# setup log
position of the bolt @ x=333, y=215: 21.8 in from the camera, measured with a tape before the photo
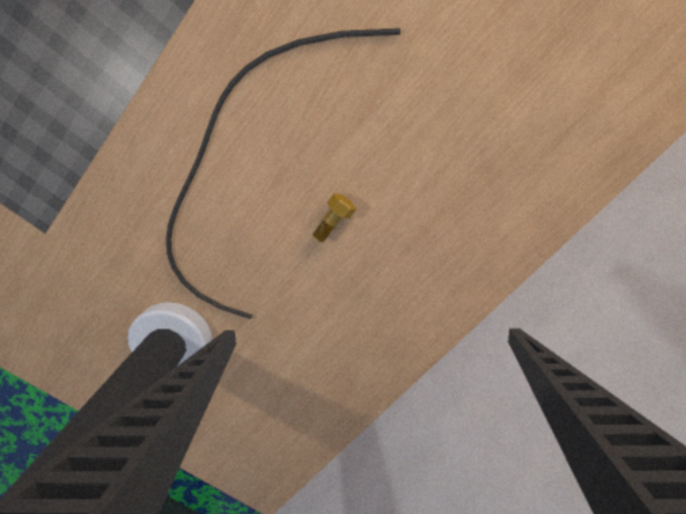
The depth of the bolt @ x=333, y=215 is 21.8 in.
